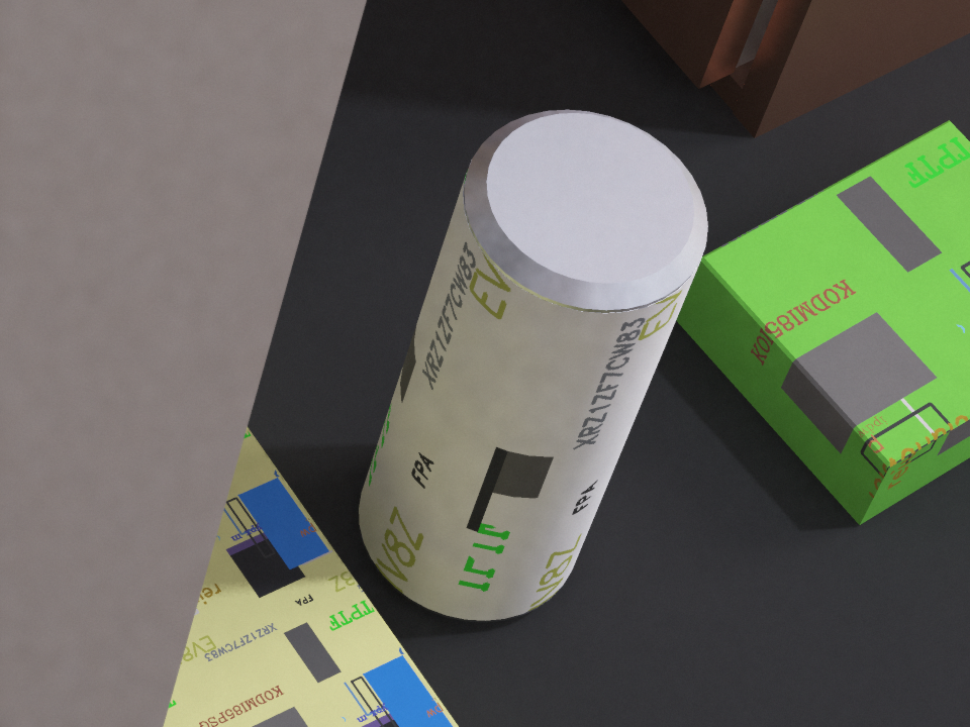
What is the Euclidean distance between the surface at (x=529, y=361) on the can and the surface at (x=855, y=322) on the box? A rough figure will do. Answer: 6 inches
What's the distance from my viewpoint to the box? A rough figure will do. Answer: 39 inches
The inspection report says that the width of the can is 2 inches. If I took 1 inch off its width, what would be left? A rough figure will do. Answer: 1 inch
